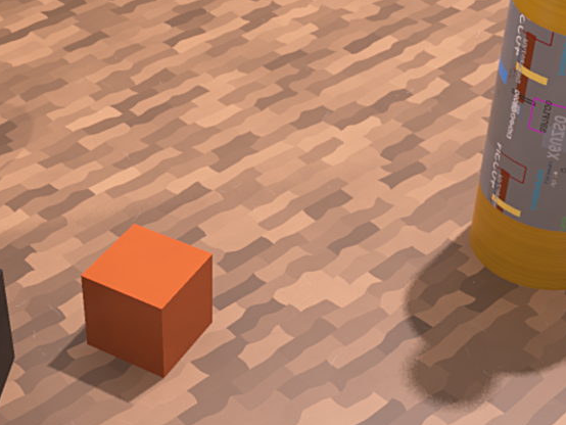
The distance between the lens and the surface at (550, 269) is 635 millimetres.
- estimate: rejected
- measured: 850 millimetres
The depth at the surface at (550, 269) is 850 millimetres.
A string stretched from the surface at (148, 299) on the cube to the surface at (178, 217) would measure 172 millimetres.
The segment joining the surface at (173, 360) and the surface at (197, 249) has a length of 74 millimetres.
